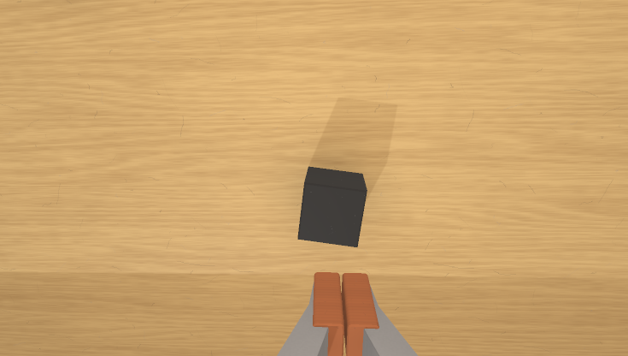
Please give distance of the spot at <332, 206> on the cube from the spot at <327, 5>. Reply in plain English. Straight-line distance, the spot at <332, 206> on the cube to the spot at <327, 5>: 12.9 centimeters.
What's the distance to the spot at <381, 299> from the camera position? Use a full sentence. The distance from the camera to the spot at <381, 299> is 29.1 centimeters.
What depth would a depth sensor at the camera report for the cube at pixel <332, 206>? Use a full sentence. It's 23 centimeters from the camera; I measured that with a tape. The distance from the camera to the cube at pixel <332, 206> is 23 centimeters.
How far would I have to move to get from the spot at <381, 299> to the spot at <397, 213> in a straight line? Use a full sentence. The segment joining the spot at <381, 299> and the spot at <397, 213> has a length of 7.5 centimeters.
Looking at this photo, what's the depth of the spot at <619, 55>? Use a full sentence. In camera coordinates, the spot at <619, 55> has a depth of 23.2 centimeters.
